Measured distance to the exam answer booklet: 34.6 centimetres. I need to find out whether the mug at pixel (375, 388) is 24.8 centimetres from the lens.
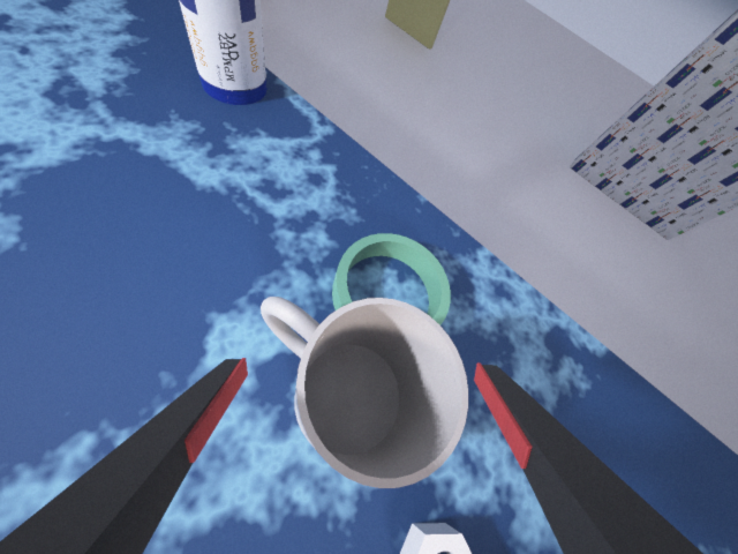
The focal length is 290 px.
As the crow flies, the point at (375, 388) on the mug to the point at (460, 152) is 181.2 centimetres.
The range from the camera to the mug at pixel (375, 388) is 20.3 centimetres.
